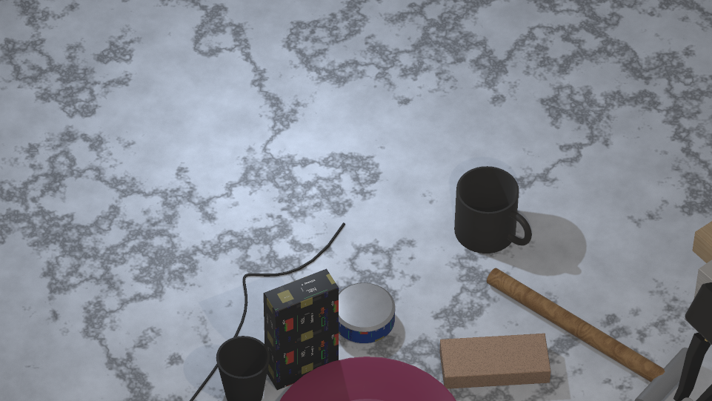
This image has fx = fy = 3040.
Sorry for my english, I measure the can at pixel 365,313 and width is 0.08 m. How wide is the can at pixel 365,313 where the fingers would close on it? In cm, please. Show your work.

Physical size ≈ 8.0 cm, as given
So the width is 8.0 cm.
